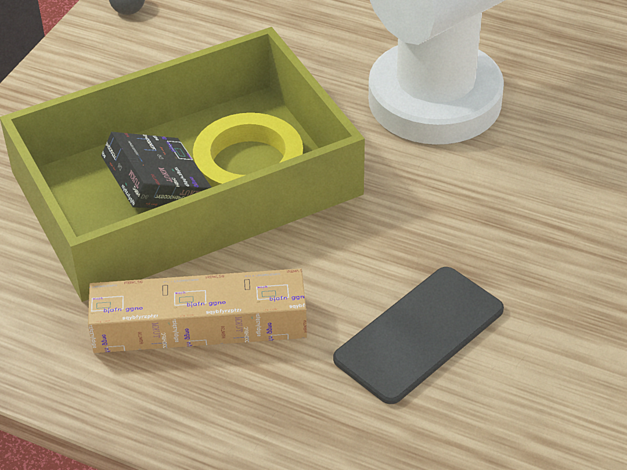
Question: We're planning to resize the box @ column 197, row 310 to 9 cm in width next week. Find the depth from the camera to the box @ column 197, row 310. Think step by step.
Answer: True size ≈ 6.2 cm
Edge pixels: (194, 276), (199, 345)
Apparent size = √((199 − 194)² + (345 − 276)²) = 69 px
Focal length ≈ 1370 px
Depth = focal length × true size / apparent size = 1370 × 6.2 / 69 = 123.1 cm
